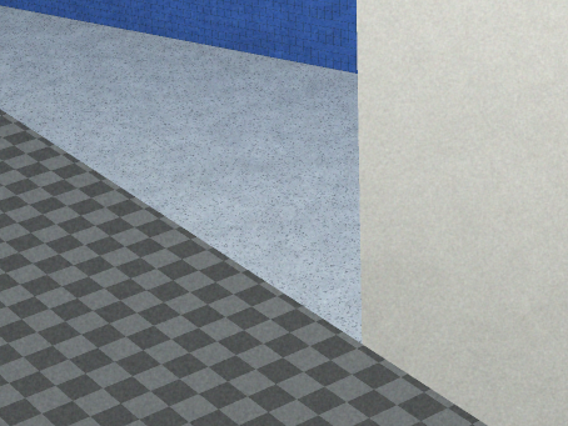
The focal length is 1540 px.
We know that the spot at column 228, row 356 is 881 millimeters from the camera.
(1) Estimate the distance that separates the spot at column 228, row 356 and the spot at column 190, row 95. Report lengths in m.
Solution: 2.321 m
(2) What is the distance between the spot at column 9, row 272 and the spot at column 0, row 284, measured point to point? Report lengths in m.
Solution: 0.014 m
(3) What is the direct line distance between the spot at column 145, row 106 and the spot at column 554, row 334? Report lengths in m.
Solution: 2.006 m
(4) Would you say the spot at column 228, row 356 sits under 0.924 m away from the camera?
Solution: Yes
